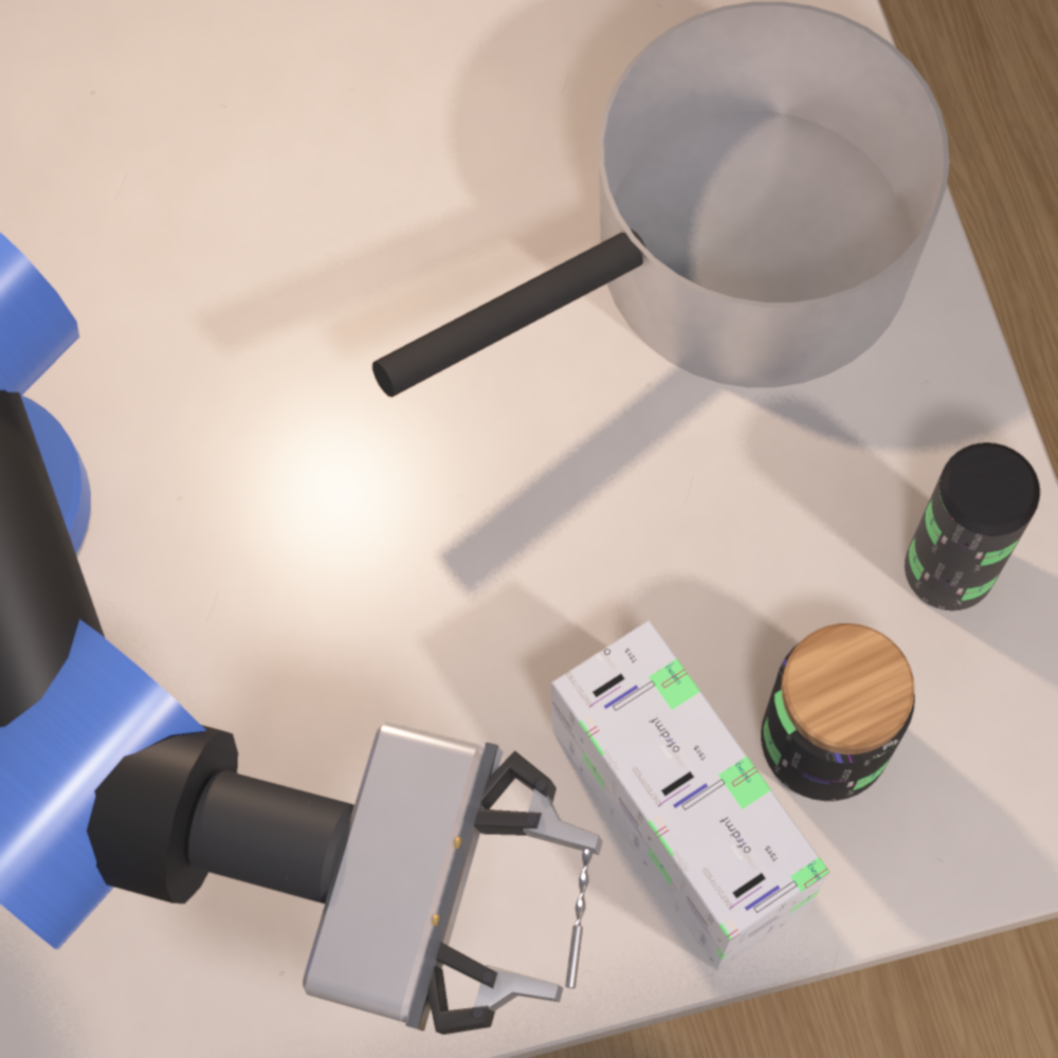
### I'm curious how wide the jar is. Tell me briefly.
Something like 71 mm.

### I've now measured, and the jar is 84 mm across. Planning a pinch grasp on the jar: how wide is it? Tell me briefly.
According to the information above, 84 mm.

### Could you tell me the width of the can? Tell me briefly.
60 mm wide.

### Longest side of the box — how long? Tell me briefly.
It's 209 mm long.

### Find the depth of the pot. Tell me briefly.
The depth is 1570 mm.

